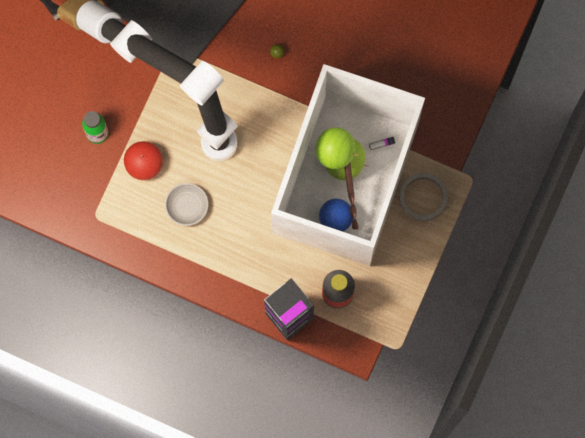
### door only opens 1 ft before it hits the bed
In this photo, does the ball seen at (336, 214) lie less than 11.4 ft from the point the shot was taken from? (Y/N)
N

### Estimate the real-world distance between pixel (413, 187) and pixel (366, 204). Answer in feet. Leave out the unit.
0.3

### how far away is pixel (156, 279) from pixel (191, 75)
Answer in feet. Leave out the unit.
1.8

